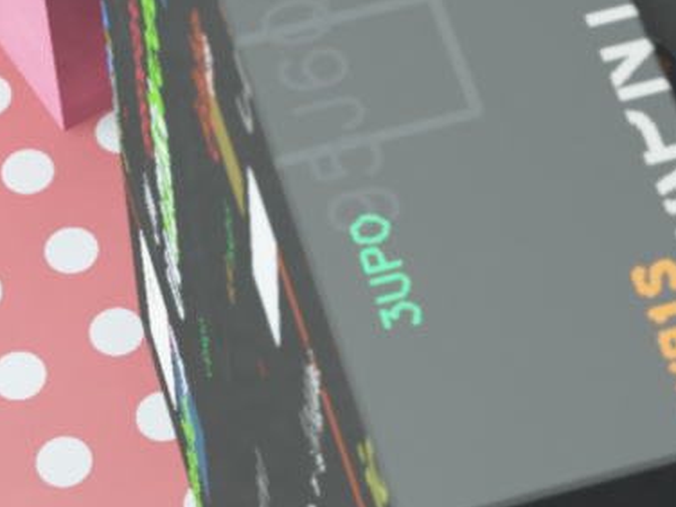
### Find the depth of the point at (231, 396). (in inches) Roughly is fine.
Approximately 20 in.

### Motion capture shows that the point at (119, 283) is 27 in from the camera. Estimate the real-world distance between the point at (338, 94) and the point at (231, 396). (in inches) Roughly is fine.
Approximately 5 in.

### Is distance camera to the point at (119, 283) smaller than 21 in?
No.

